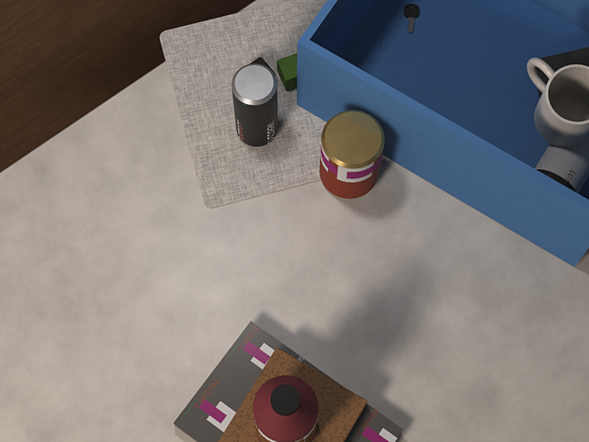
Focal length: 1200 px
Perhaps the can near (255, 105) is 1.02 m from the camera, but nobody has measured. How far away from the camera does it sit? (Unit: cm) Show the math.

Physical span ≈ 5.2 cm
Edge pixels: (233, 105), (277, 104)
Span in pixels = √((277 − 233)² + (105 − 104)²) = 44 px
Depth = focal length × physical span ÷ span in pixels = 1200 × 5.2 ÷ 44 = 141.8 cm
